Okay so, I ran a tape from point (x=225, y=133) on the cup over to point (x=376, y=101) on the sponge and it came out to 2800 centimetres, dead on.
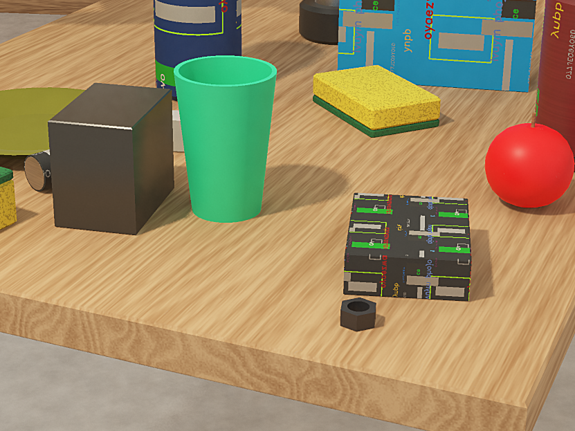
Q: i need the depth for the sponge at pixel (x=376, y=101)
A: 98.6 centimetres.
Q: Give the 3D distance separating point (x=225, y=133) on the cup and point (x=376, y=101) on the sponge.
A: I think there's been a mix-up: it looks like 21.9 centimetres, not 2800 centimetres.
